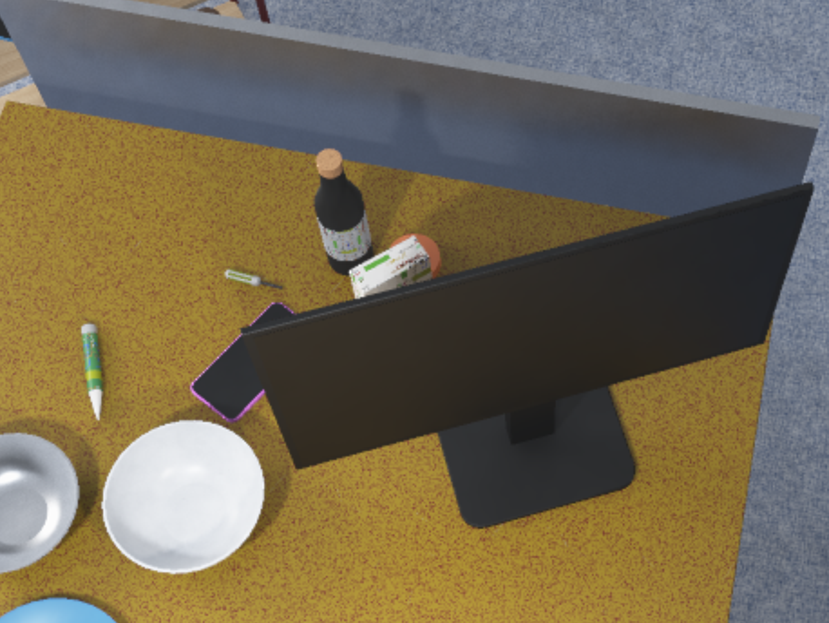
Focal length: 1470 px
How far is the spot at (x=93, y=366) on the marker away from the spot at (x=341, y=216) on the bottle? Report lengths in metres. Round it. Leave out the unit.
0.4
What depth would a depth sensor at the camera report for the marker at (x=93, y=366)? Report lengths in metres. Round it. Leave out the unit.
1.8
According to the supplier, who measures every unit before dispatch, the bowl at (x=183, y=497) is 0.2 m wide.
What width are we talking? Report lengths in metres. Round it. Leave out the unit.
0.2
